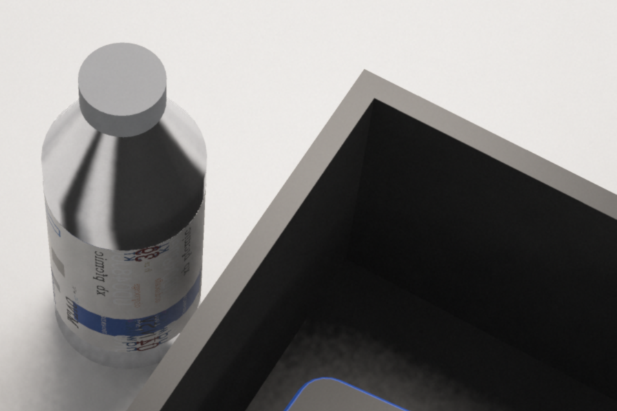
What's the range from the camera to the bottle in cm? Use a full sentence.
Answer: The depth at the bottle is 68.4 centimetres.
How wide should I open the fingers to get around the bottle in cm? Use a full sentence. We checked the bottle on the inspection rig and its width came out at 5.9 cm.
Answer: The true width of the bottle is 5.9 centimetres.
